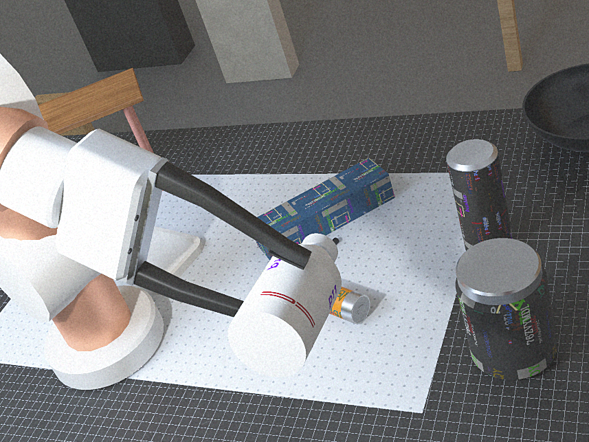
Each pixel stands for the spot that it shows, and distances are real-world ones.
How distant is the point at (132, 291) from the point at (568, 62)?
approximately 2.014 m

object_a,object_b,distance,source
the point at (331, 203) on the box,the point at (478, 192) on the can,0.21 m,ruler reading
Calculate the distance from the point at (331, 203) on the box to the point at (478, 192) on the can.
0.21 m

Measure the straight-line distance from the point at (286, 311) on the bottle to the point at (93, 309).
approximately 0.411 m

